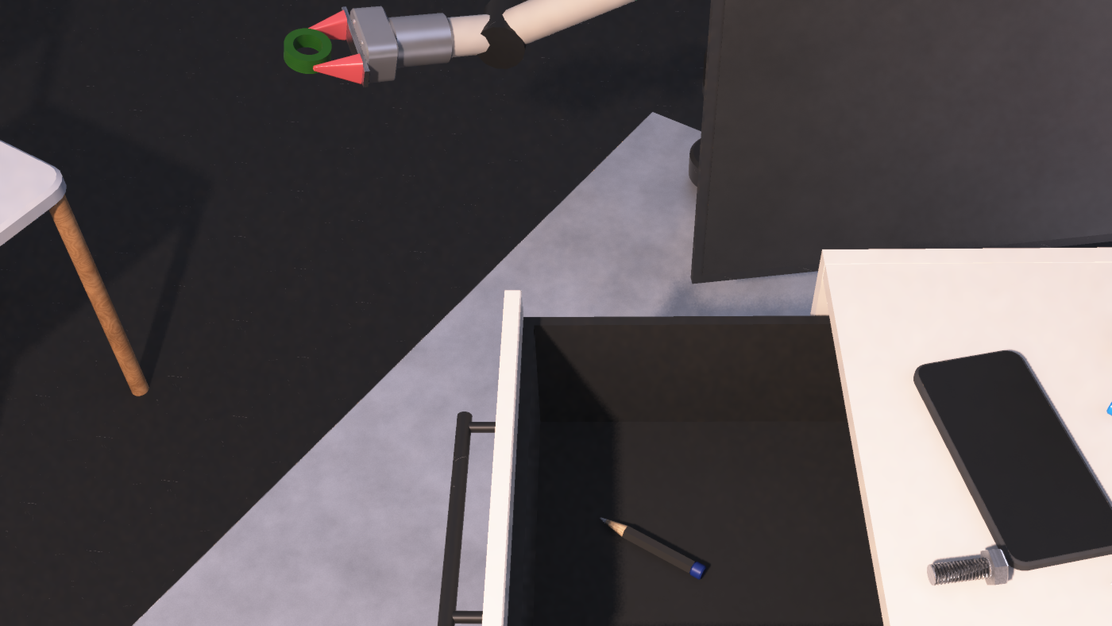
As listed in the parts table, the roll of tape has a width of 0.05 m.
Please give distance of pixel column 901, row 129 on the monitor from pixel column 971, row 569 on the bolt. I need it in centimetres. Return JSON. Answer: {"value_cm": 46.8}
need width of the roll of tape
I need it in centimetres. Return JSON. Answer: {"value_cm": 5}
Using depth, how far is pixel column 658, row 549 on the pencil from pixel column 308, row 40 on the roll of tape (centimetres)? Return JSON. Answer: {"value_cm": 76.1}
